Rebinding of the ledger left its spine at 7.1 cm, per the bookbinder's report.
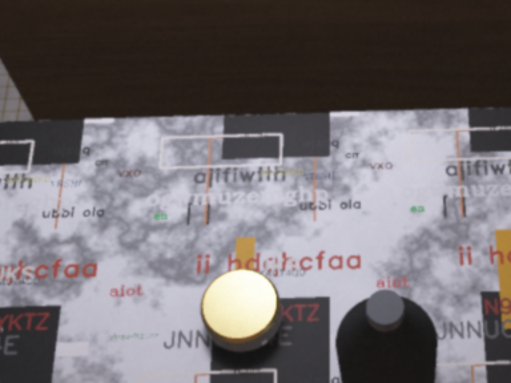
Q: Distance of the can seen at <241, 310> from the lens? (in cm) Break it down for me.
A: True size: about 8.2 cm
Edge pixels: (204, 322), (278, 298)
Apparent size = sqrt((278 - 204)^2 + (322 - 298)^2) = 78 px
Focal length: about 1110 px
Distance from the camera = focal length * true size / apparent size = 1110 * 8.2 / 78 = 116.7 cm
